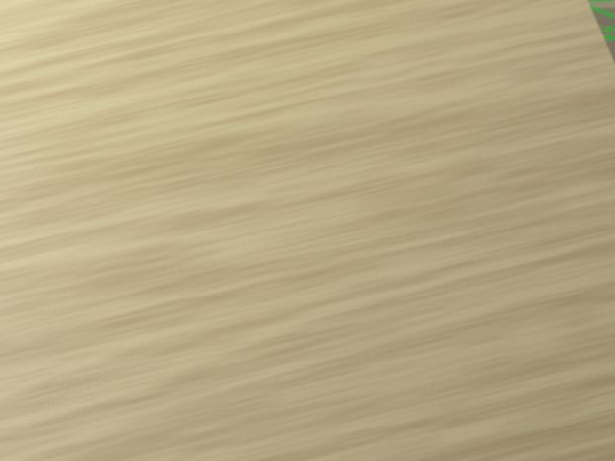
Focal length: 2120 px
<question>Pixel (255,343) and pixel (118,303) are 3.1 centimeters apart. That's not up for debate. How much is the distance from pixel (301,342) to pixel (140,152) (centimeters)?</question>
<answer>I get 6 centimeters.</answer>
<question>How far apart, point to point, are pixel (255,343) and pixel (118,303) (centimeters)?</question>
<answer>I'll go with the given 3.1 centimeters.</answer>
